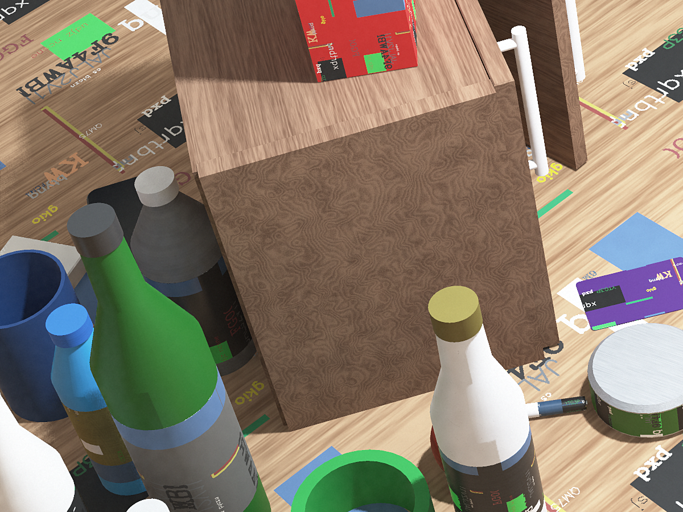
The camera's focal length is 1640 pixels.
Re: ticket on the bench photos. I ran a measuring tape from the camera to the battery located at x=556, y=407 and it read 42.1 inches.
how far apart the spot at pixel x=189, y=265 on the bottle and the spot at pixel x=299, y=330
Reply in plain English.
It comes to 3.7 inches.
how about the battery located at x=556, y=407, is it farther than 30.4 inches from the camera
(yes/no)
yes
